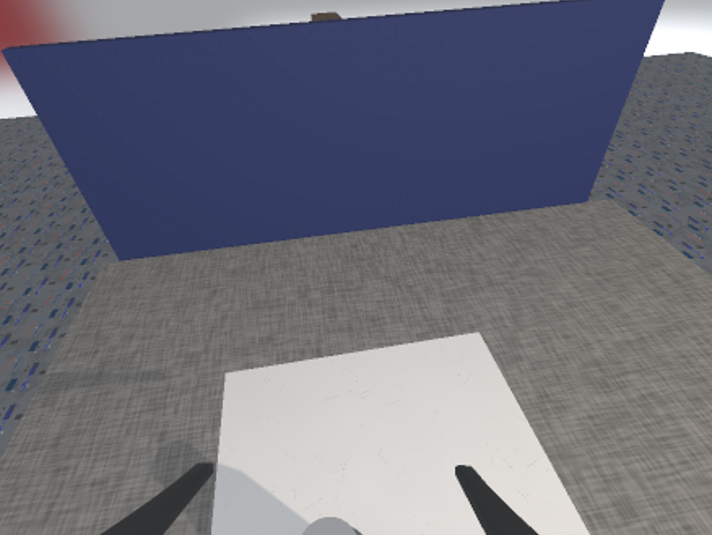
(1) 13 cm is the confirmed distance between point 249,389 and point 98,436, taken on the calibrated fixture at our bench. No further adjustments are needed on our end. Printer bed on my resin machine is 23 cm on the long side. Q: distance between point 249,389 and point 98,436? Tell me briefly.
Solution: The segment joining point 249,389 and point 98,436 has a length of 13 cm.
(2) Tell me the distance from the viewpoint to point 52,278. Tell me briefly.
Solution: Along the camera's viewing axis, point 52,278 is 187.5 cm out.
